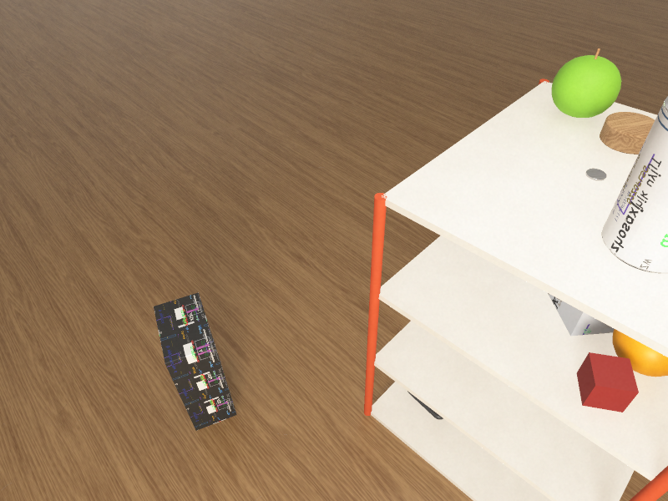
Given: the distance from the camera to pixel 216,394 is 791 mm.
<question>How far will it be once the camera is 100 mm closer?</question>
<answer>691 mm</answer>
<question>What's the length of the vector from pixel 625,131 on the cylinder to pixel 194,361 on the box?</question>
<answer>646 mm</answer>
